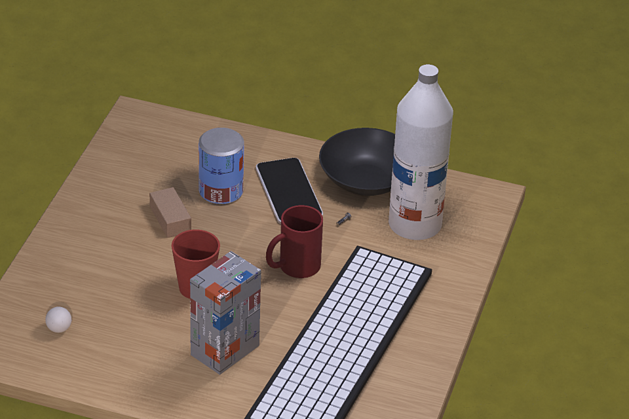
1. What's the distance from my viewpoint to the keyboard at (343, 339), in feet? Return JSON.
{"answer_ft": 10.3}
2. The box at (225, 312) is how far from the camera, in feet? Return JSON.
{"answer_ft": 9.9}
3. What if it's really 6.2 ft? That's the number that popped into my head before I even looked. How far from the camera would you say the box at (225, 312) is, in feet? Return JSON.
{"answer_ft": 9.9}
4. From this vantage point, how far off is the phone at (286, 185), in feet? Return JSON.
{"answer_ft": 11.3}
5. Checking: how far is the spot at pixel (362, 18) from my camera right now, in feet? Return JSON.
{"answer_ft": 17.6}
